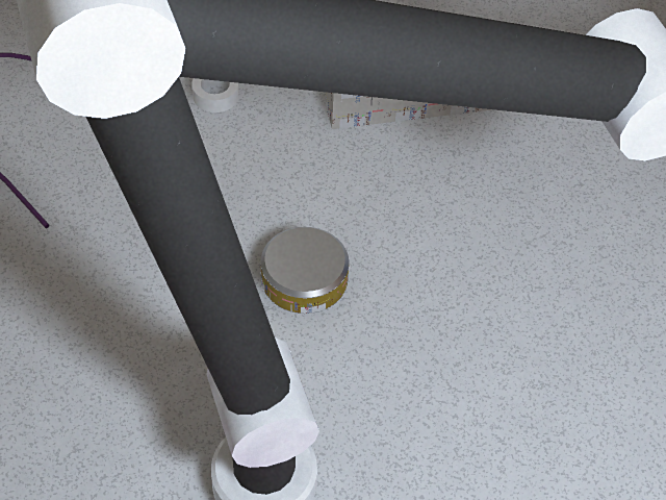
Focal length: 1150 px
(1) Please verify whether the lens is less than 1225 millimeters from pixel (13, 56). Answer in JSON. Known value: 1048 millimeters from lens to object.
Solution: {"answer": true}
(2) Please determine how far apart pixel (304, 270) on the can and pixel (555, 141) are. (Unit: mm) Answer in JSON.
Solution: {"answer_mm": 276}
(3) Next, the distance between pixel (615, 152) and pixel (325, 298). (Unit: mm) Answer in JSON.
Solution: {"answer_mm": 308}
